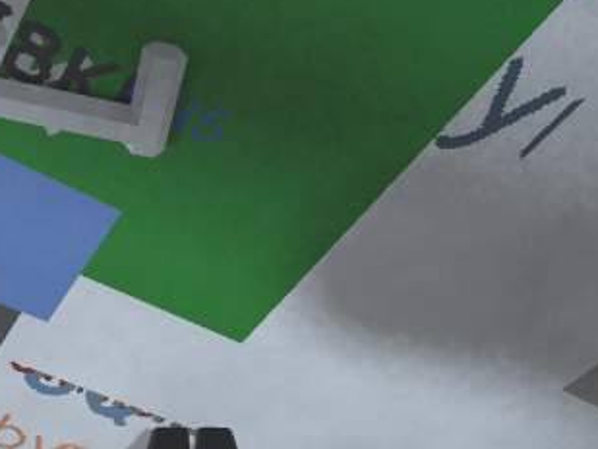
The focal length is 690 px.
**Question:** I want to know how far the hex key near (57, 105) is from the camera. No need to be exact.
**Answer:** 14cm, roughly.

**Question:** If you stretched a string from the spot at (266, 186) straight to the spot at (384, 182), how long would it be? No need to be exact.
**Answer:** Roughly 3cm in a straight line.

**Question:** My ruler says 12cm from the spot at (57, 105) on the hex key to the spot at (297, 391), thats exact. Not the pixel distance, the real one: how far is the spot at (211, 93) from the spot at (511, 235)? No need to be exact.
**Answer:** It comes to 9cm.

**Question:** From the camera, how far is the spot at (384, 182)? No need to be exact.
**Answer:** It's 17cm away.

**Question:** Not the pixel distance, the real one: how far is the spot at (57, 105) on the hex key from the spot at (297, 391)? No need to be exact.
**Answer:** I get 12cm.

